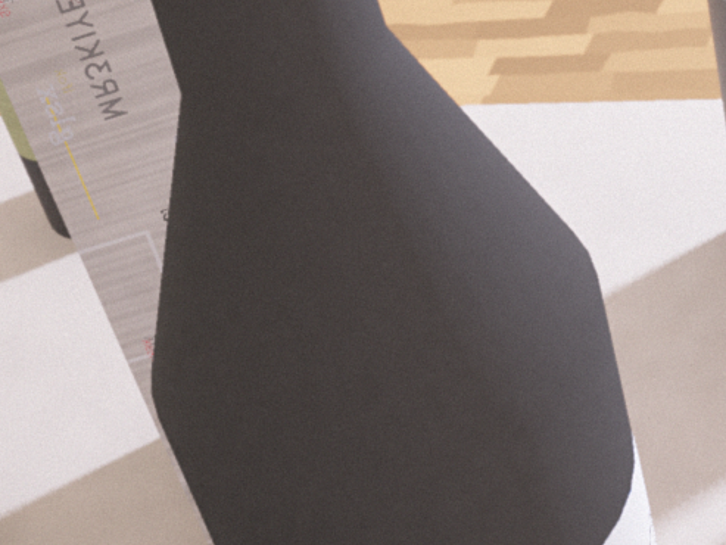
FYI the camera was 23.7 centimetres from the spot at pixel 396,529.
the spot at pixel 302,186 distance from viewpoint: 22.2 centimetres
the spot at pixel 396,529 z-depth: 23.7 centimetres
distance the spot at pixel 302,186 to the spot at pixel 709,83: 158.2 centimetres
